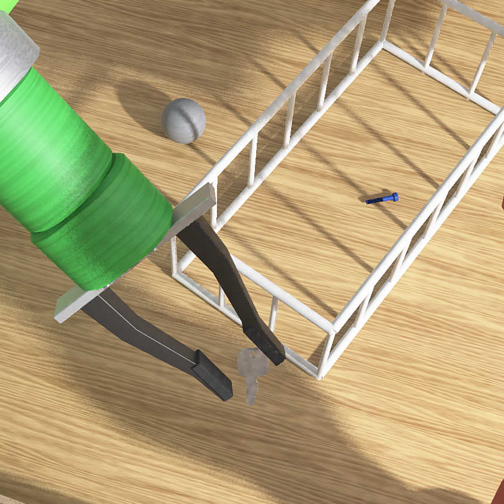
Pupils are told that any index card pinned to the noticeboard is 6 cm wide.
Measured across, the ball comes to 4 cm.
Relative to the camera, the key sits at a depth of 58 cm.
